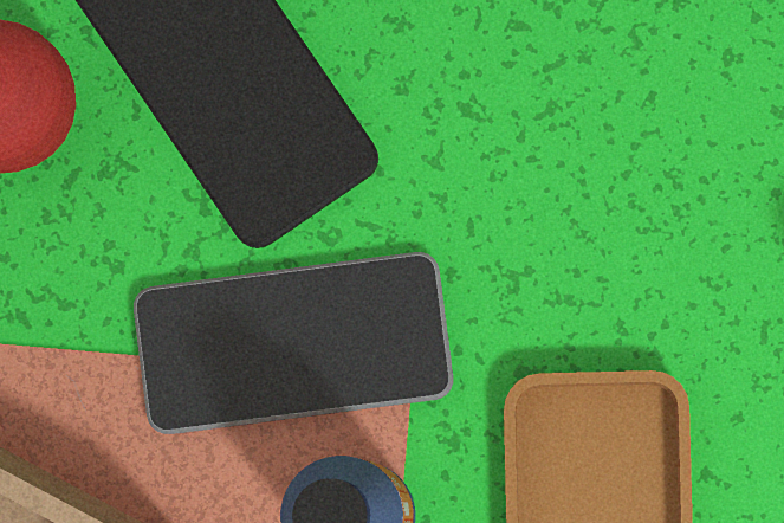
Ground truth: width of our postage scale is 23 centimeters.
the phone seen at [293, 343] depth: 85.7 centimeters
